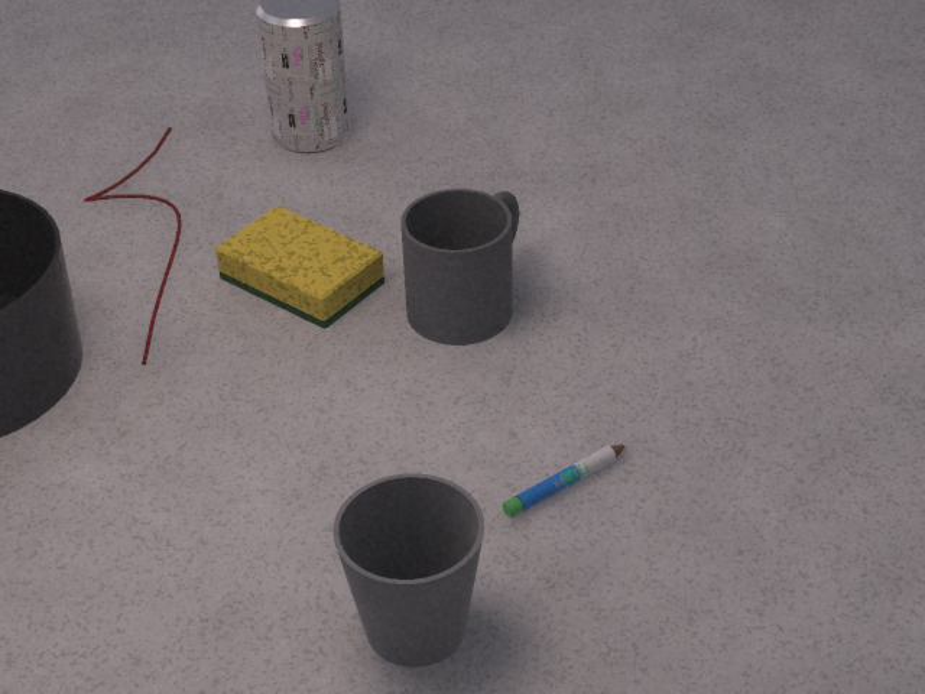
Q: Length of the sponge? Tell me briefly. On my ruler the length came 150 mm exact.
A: The stated value is 150 mm.
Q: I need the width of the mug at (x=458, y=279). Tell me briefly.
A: 100 mm wide.
